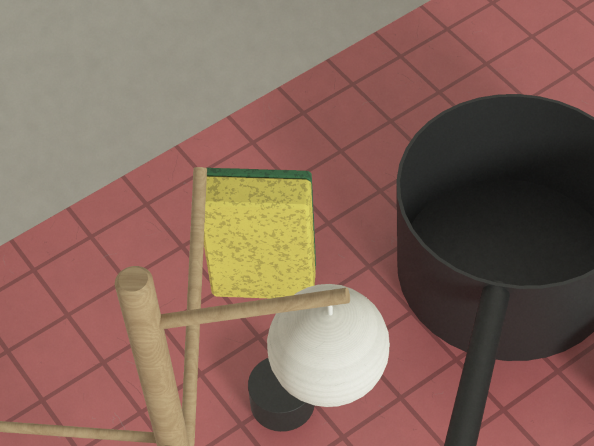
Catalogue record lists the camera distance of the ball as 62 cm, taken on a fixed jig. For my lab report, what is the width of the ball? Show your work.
Depth = 62.0 cm (as stated)
Edges: (287, 390), (370, 302)
Span in the image = √((370 - 287)² + (390 - 302)²) = 121 px
Focal length ≈ 1370 px
Real span = depth · span in the image / focal length = 62.0 · 121 / 1370 = 5.5 cm
